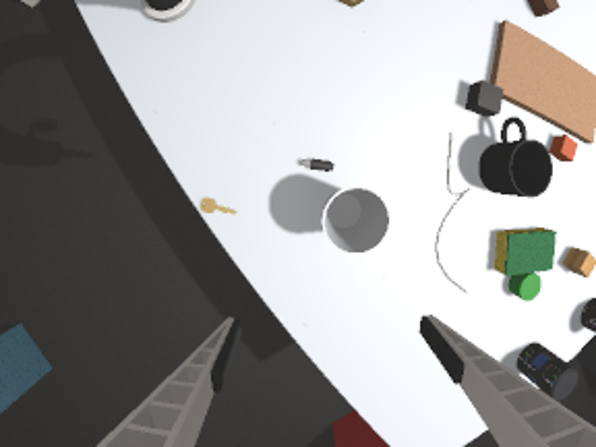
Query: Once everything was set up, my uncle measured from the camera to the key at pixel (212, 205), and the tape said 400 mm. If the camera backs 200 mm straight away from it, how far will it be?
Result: 600 mm
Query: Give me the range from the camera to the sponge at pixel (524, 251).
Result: 387 mm
